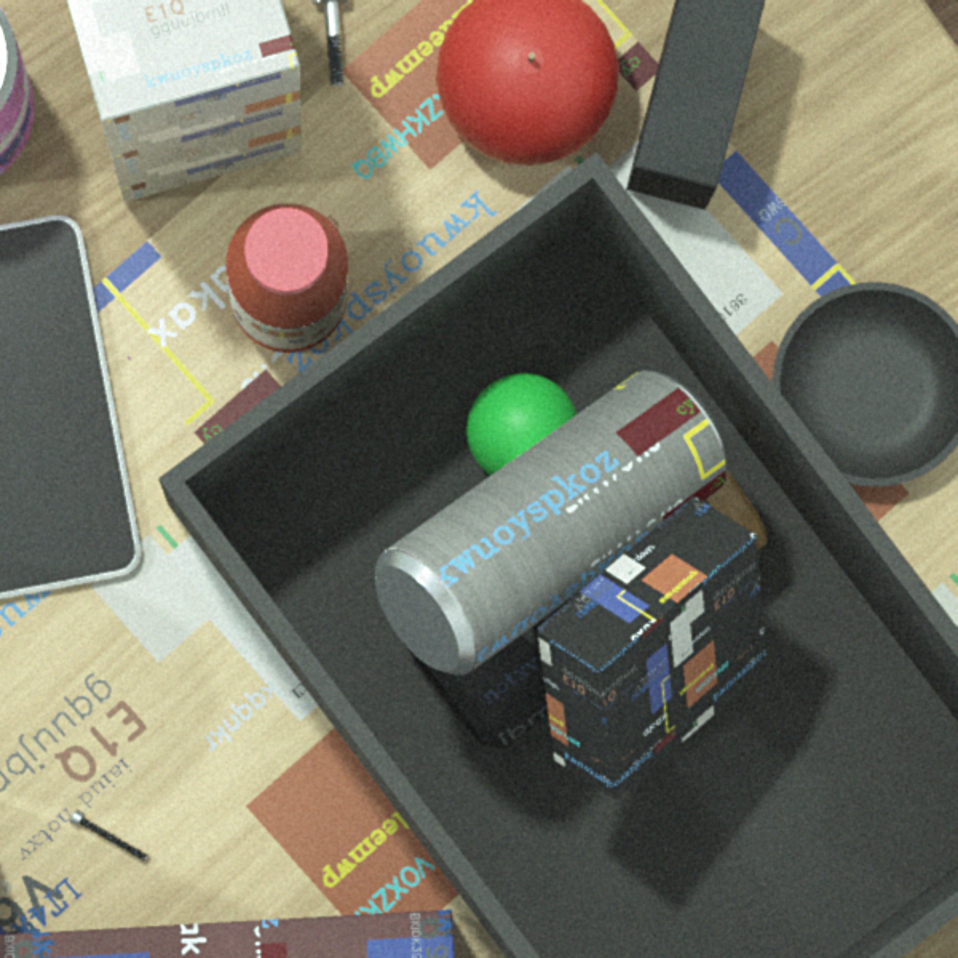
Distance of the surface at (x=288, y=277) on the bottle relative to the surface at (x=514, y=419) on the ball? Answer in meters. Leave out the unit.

0.13

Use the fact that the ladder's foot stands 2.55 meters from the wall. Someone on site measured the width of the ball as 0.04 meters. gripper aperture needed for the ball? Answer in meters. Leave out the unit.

0.04

